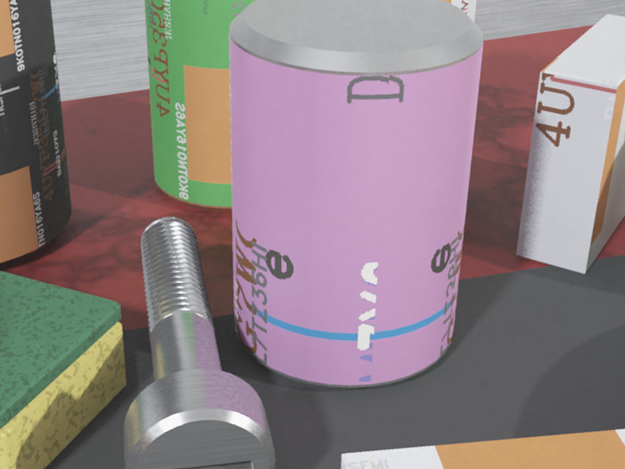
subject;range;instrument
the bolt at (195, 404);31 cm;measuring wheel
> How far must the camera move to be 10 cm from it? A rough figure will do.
It works out to 21 cm.
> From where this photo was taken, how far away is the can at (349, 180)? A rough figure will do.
The camera is 35 cm from the can at (349, 180).
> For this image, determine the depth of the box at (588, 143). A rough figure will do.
It's 45 cm away.
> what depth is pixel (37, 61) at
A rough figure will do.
The depth is 44 cm.
